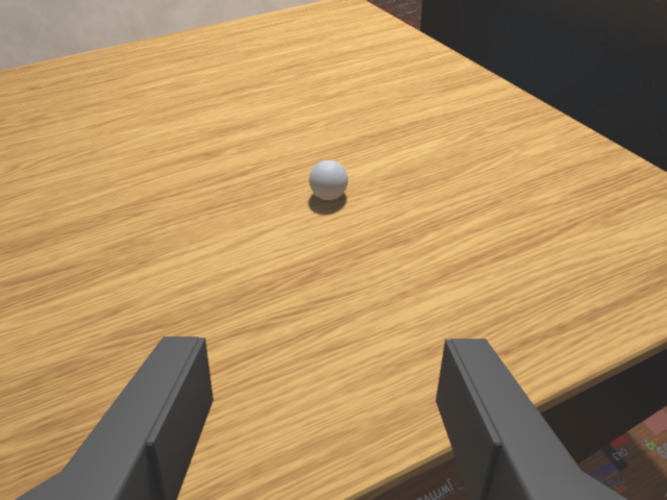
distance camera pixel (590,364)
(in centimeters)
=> Roughly 26.3 centimetres.
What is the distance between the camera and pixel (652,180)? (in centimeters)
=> Roughly 38 centimetres.
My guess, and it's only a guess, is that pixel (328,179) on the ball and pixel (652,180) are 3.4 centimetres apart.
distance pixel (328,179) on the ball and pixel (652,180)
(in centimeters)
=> 32.1 centimetres or so.
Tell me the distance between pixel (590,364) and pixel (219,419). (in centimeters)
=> Estimated: 25.5 centimetres.
